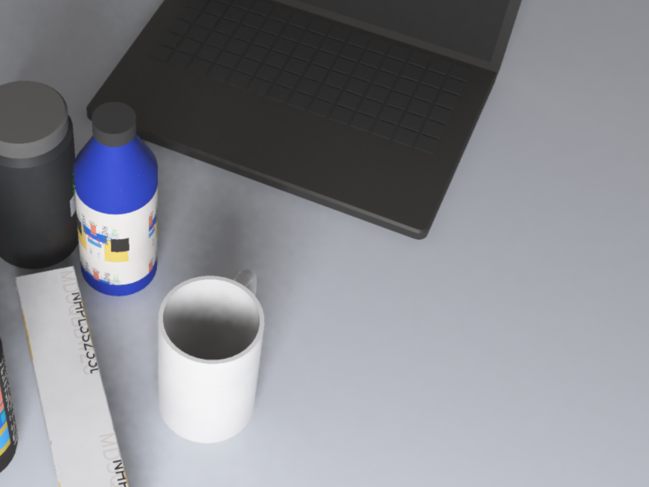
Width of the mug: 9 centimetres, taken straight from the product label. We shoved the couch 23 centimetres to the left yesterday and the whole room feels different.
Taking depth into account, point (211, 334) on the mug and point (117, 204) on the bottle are 15.5 centimetres apart.
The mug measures 9 centimetres across.
